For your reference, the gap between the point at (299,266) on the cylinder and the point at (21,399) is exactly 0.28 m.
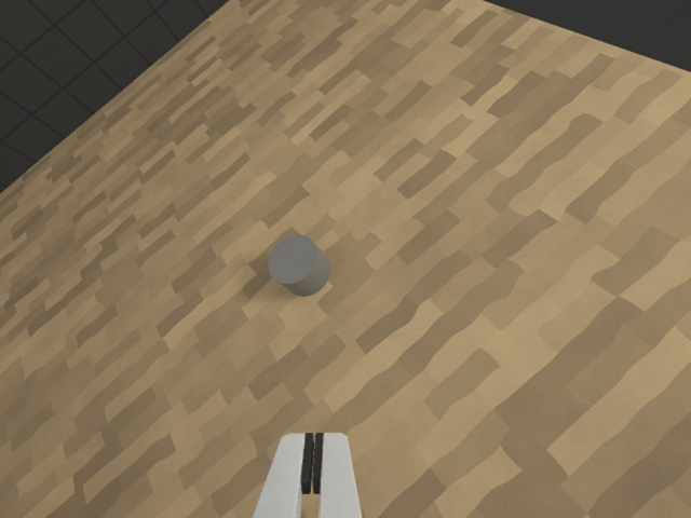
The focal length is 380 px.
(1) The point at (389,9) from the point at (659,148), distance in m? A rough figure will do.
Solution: 0.28 m
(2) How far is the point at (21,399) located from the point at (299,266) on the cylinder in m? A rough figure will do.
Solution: 0.28 m
